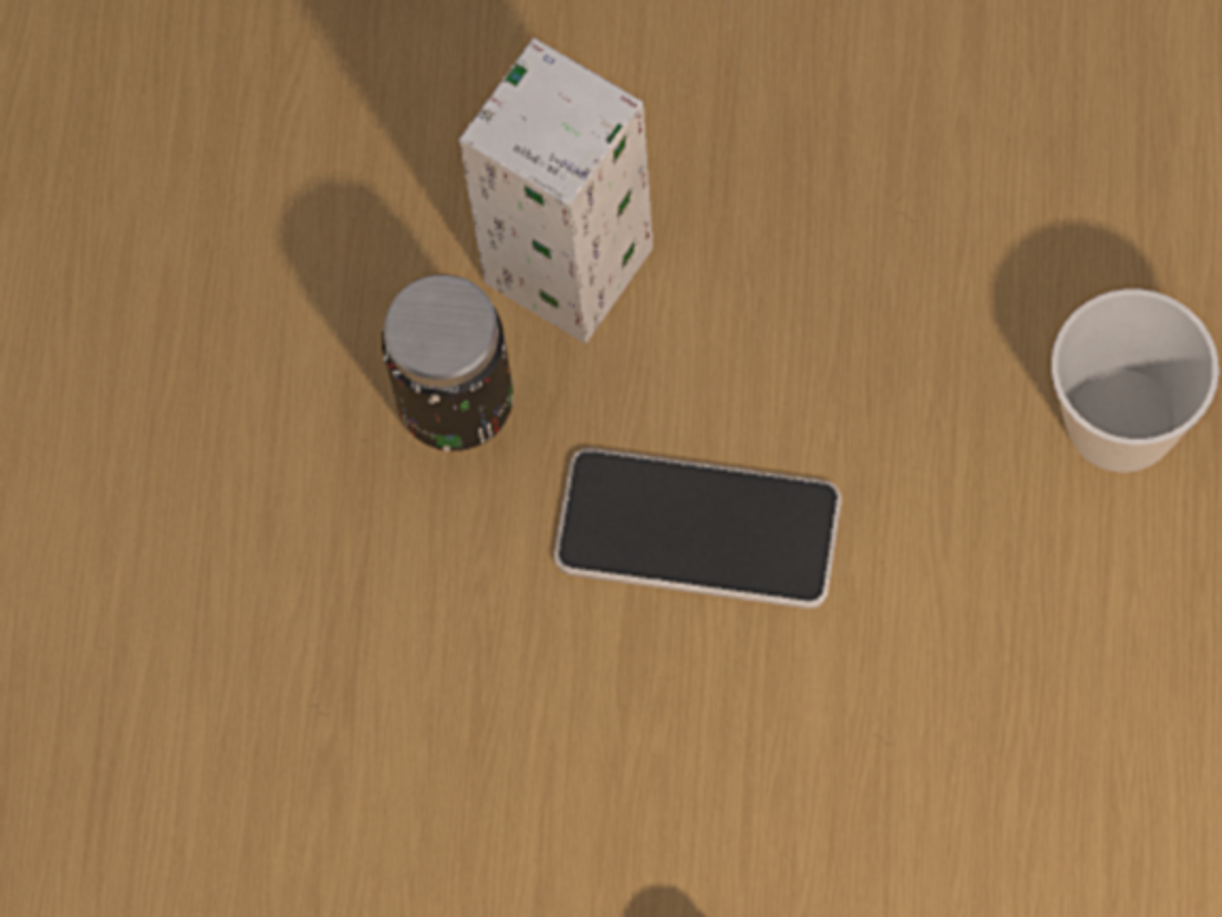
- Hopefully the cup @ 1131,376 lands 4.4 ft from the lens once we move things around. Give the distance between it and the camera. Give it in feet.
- 7.2 ft
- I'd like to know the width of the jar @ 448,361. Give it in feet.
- 0.2 ft
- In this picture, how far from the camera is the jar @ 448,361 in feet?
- 6.8 ft
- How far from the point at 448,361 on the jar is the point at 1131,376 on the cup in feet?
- 1.3 ft
